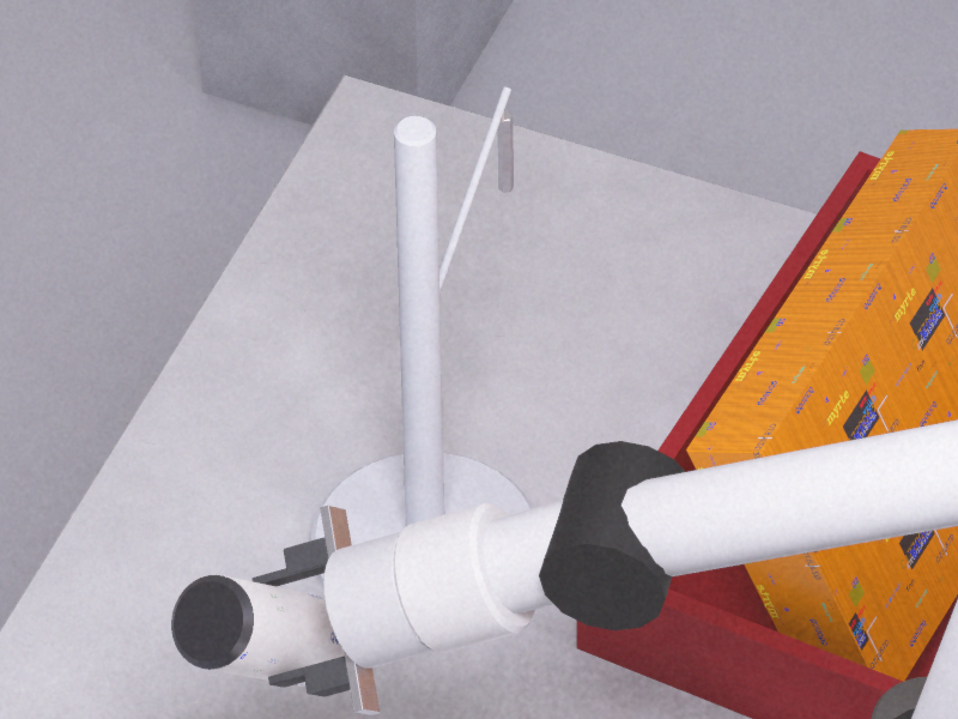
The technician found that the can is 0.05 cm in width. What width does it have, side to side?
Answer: That 0.05 cm doesn't fit this picture. I'd estimate 0.05 m.
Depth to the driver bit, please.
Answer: Approximately 3.43 m
